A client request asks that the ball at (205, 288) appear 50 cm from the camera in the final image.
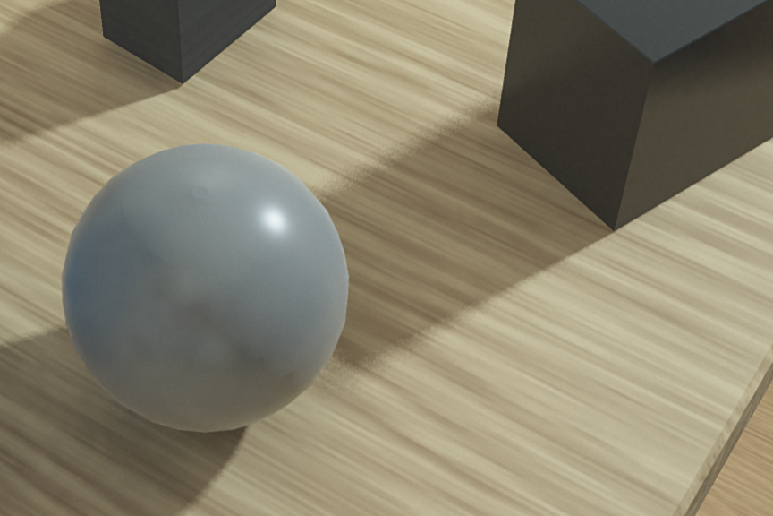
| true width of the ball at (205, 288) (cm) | 6.5 |
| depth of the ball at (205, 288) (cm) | 35.4 |
